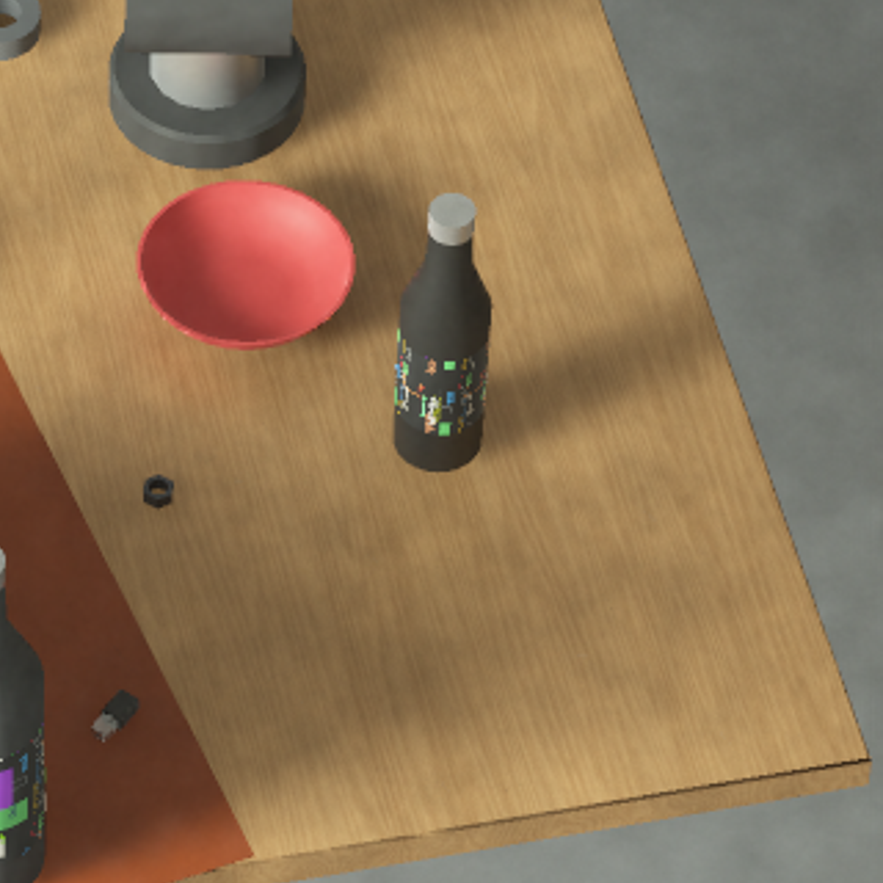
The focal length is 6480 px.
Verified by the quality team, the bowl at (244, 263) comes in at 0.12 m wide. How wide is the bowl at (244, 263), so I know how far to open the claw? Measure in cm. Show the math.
Actual span = 12.0 cm (given)
There's nothing to calculate: the width is 12.0 cm.
